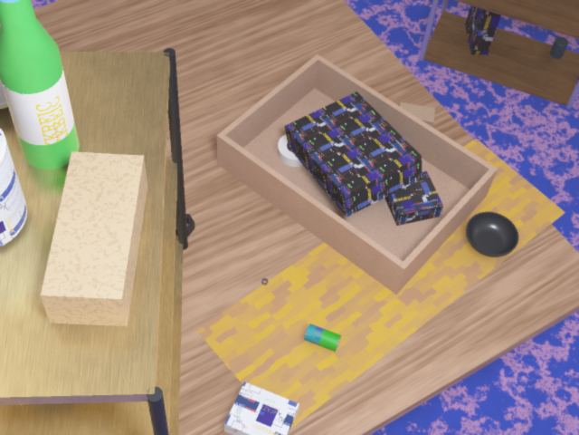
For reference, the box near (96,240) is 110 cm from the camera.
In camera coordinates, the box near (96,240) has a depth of 110 cm.
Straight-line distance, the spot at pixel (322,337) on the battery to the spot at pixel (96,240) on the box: 72.8 cm.
